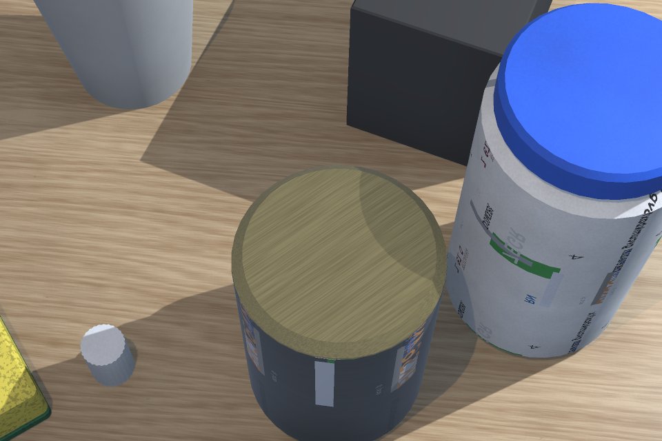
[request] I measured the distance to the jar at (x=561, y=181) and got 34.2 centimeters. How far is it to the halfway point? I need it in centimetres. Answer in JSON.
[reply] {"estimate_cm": 17.1}
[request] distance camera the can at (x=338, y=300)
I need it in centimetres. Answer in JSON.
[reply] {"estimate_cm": 35.6}
